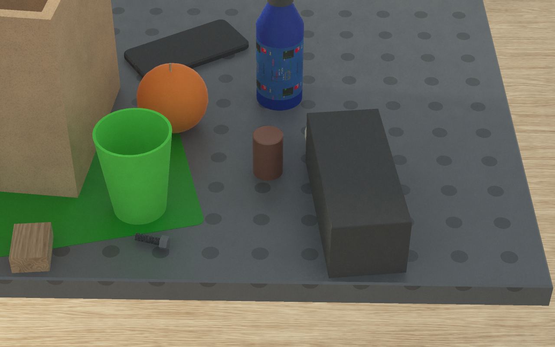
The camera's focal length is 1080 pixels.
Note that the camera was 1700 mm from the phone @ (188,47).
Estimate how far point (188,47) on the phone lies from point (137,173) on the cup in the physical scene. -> Roughly 417 mm.
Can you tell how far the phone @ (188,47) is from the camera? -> 1700 mm.
